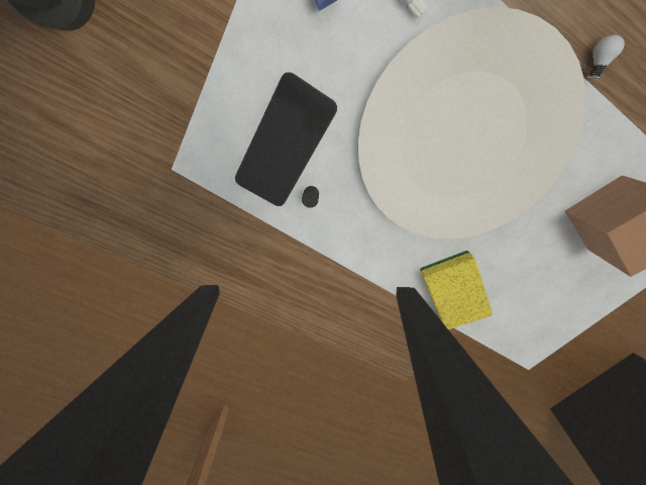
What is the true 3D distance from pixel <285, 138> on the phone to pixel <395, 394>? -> 73.5 inches
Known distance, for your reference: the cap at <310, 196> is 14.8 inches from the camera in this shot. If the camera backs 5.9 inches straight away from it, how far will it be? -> 20.7 inches
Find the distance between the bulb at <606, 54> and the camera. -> 12 inches
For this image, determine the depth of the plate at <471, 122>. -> 13.9 inches
